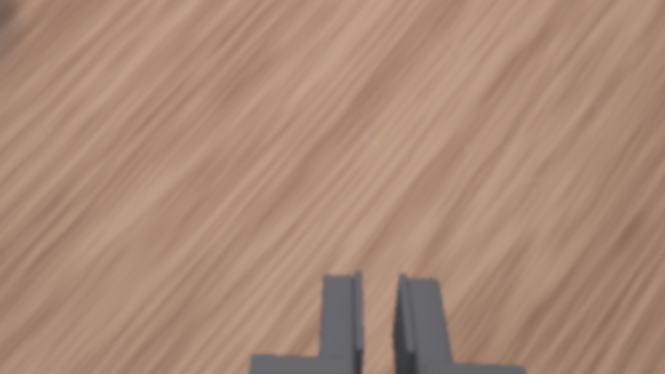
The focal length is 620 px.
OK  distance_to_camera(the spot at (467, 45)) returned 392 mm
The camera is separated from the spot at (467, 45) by 392 mm.
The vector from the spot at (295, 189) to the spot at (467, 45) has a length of 143 mm.
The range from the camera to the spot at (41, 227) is 363 mm.
